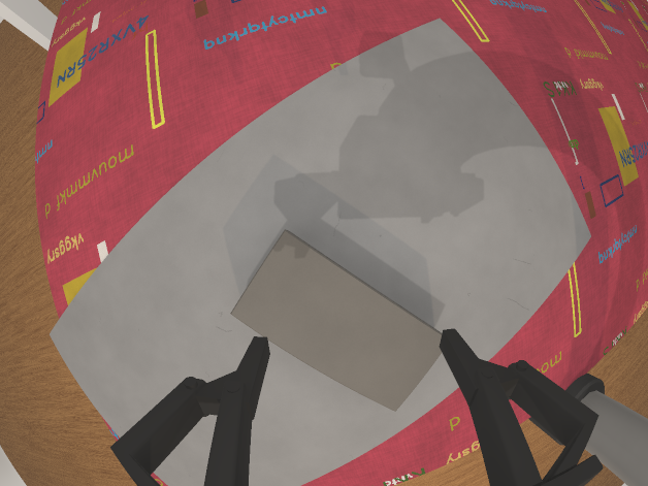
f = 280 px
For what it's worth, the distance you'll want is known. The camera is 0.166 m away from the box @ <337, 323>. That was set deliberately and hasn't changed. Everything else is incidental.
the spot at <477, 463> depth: 1.078 m
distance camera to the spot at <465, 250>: 0.198 m
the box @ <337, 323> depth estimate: 0.166 m
